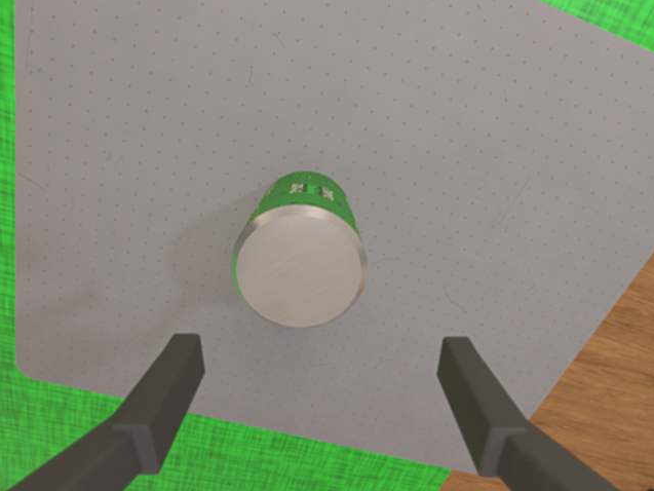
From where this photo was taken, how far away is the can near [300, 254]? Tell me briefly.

Depth: 6.9 inches.

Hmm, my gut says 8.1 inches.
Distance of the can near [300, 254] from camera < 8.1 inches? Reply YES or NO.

YES

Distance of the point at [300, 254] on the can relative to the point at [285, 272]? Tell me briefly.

roughly 0.5 inches

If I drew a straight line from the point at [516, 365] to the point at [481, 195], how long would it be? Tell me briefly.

About 7.5 inches apart.

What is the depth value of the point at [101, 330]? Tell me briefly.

I'd estimate 12.5 inches.

